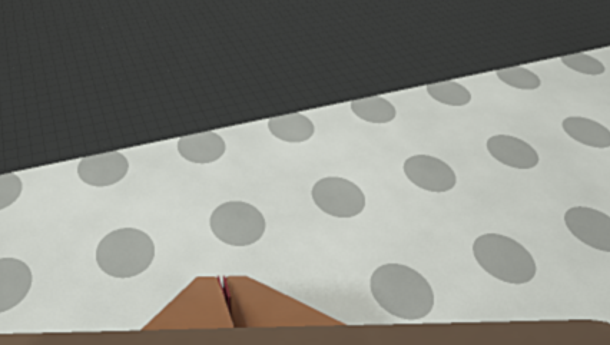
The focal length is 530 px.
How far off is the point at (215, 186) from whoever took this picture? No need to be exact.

Roughly 29 centimeters.

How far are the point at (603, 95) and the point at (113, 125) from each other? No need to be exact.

Roughly 123 centimeters.

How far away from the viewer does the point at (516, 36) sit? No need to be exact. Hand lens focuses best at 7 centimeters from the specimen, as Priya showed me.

Roughly 202 centimeters.

